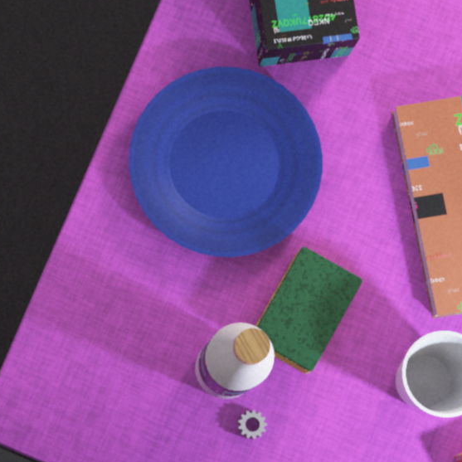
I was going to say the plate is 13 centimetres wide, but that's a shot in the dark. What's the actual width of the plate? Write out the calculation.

Distance from the camera: about 160.7 cm
Opposite edges: (128, 161), (322, 161)
Size in the image = 322 - 128 = 194 px
Focal length: about 1620 px
True size = distance from the camera * size in the image / focal length = 160.7 * 194 / 1620 = 19.2 cm
